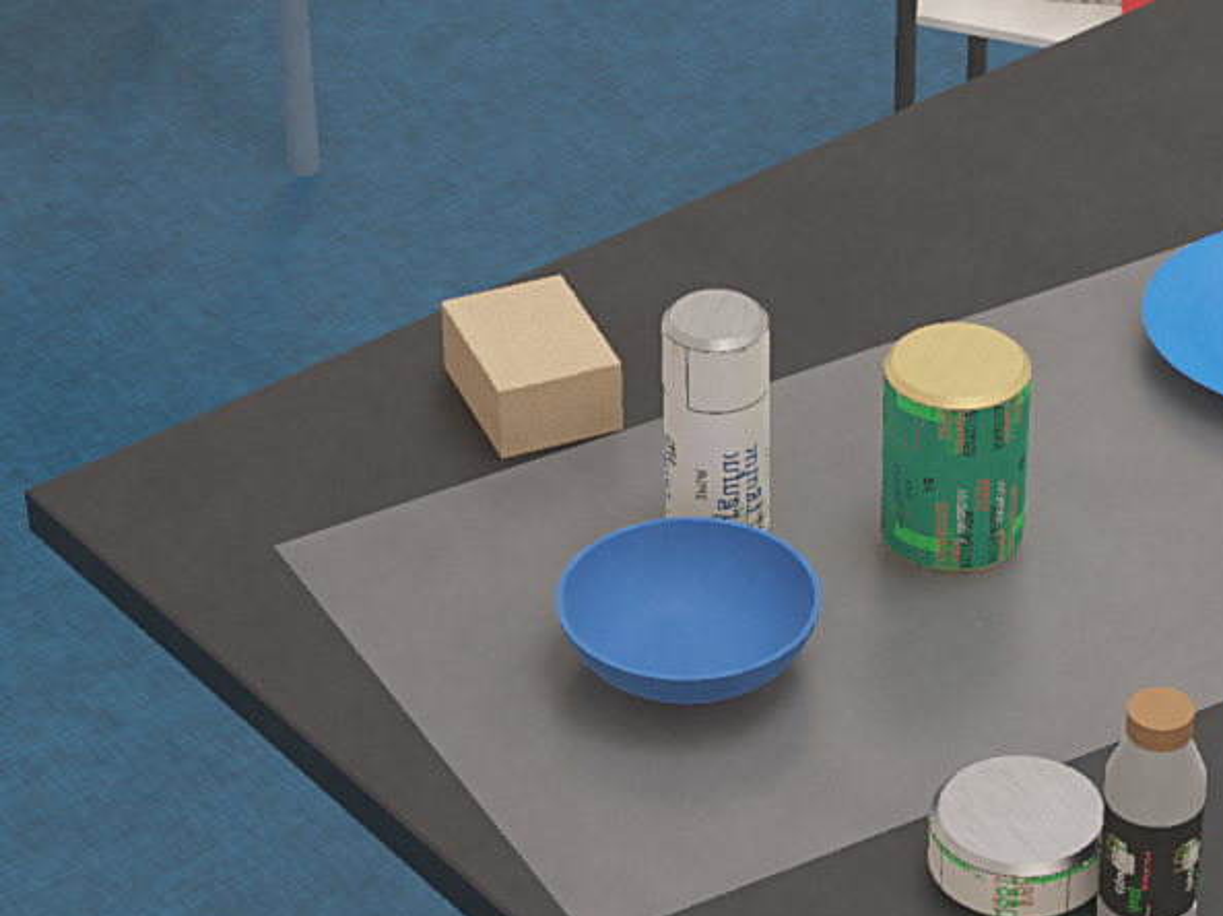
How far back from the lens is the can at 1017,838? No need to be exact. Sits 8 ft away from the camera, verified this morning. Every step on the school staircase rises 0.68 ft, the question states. 8 ft
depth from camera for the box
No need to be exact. 9 ft
